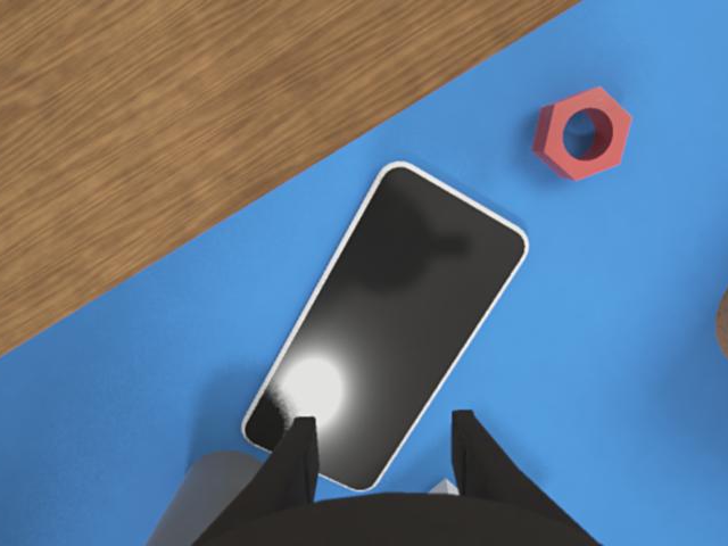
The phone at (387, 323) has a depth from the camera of 21.9 centimeters.
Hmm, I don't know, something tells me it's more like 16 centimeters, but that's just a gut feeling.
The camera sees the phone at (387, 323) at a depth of 21.9 centimeters.
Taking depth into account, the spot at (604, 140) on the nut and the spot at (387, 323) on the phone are 12.2 centimeters apart.
